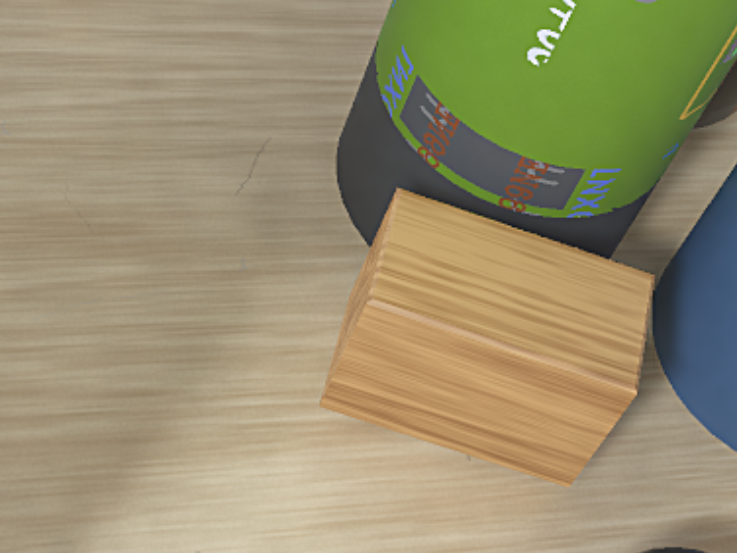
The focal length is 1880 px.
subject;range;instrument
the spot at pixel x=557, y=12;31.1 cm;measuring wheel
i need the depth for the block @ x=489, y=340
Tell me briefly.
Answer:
That's 32.8 cm.
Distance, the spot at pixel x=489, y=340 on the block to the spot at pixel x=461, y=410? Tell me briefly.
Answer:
2.3 cm
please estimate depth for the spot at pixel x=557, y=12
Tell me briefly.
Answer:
From what you told me, 31.1 cm.
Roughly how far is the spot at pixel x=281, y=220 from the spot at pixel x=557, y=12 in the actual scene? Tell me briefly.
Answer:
I get 8.9 cm.
